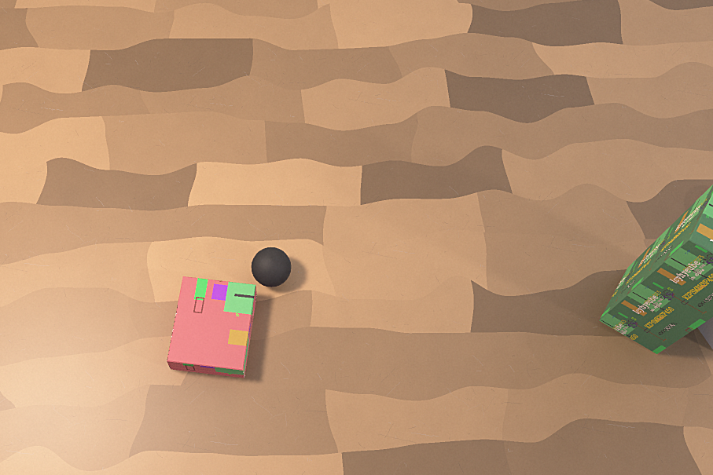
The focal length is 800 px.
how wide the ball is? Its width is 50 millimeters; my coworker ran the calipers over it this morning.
50 millimeters
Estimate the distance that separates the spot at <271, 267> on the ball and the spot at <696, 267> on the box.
approx. 494 millimeters
